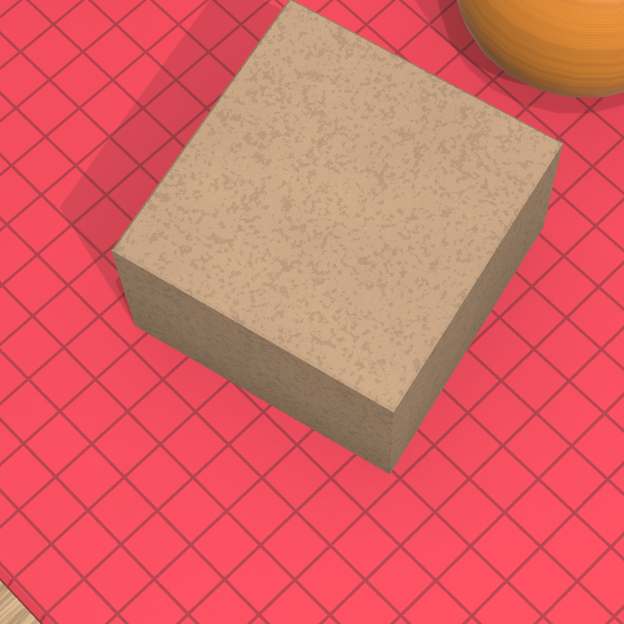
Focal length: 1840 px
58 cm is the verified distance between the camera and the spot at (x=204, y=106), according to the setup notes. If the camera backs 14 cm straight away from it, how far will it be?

Going by the figure you gave, it's 72 cm.

